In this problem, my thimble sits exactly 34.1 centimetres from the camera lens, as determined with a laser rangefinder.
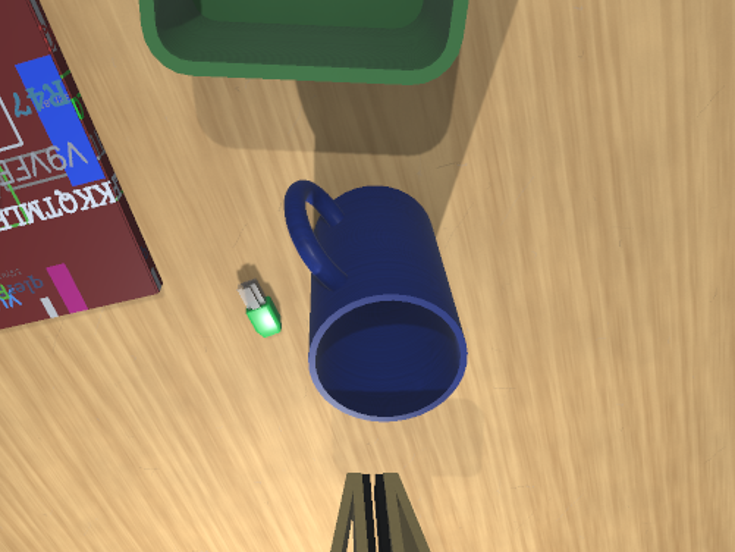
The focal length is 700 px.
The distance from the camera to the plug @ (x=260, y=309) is 40.4 centimetres.
